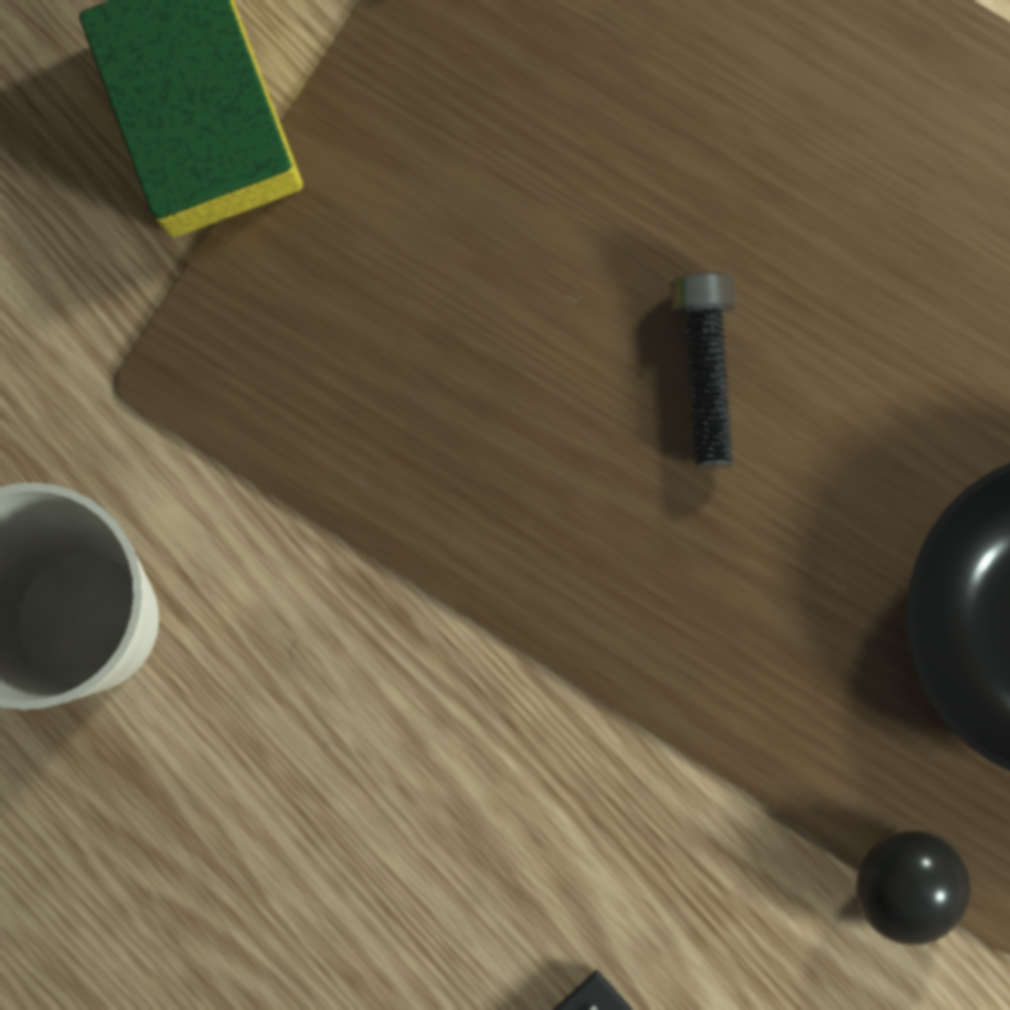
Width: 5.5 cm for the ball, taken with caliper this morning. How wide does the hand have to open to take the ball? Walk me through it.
Actual span ~ 5.5 cm (your figure)
No estimate is needed, so the answer is 5.5 cm.
